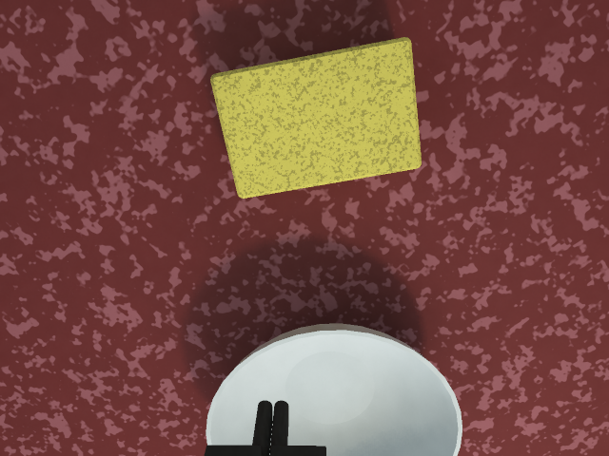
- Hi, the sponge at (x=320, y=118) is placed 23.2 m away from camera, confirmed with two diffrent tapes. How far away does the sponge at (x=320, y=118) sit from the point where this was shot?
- It looks closer to 23.2 cm, so I'd double-check that 23.2 m.
